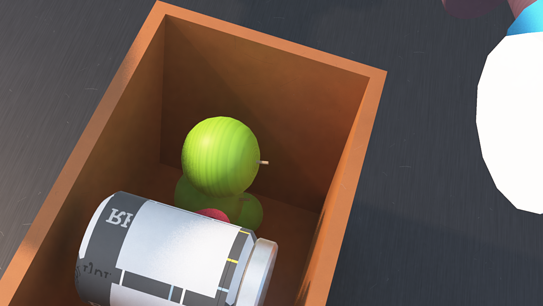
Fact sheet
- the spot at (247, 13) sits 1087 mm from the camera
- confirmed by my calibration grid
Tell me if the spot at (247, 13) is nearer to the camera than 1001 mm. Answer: No
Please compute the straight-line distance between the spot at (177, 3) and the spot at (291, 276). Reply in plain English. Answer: A straight line from the spot at (177, 3) to the spot at (291, 276) would be 436 mm long.
